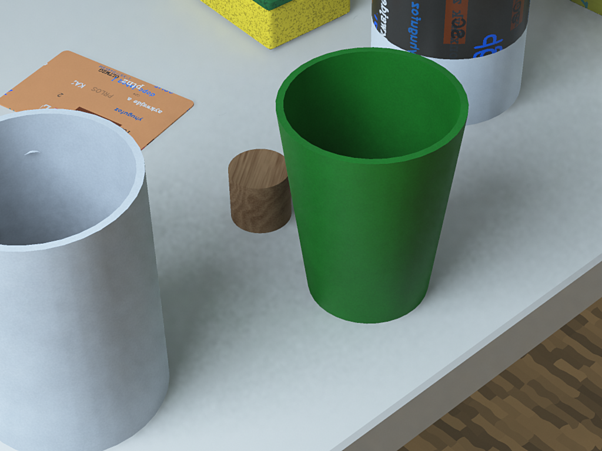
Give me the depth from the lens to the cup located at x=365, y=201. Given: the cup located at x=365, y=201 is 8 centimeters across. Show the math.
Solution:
Physical size = 8.0 cm (from the question)
Edge pixels: (286, 165), (447, 202)
Size in the image = √((447 − 286)² + (202 − 165)²) = 165 px
Focal length ≈ 1400 px
Distance from the camera = focal length × physical size ÷ size in the image = 1400 × 8.0 ÷ 165 = 67.9 cm
